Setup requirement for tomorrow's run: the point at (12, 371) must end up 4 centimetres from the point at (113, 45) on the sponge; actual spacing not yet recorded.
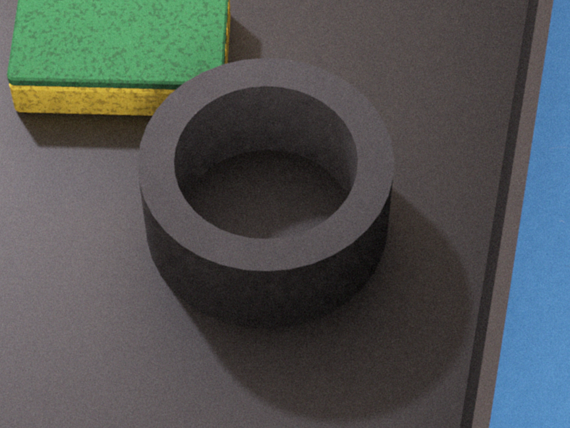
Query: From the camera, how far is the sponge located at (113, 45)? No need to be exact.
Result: 75 centimetres.
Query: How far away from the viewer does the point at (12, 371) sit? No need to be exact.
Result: 69 centimetres.
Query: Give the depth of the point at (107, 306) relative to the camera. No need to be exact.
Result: 71 centimetres.
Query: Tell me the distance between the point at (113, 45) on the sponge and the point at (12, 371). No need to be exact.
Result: 16 centimetres.
